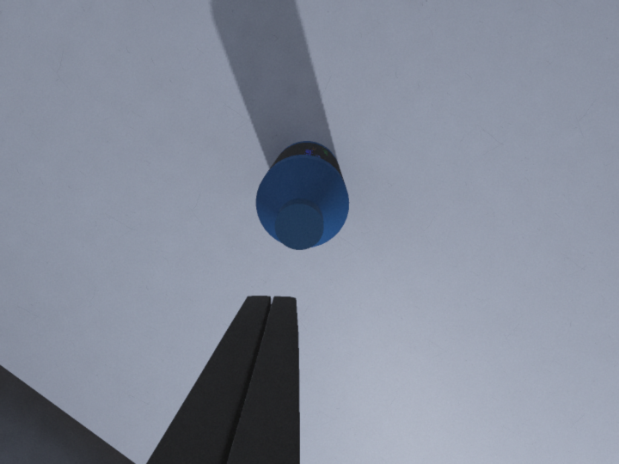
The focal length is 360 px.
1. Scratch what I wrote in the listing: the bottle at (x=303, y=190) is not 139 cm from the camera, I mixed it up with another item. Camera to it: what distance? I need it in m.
0.234 m
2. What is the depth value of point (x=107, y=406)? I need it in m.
0.487 m
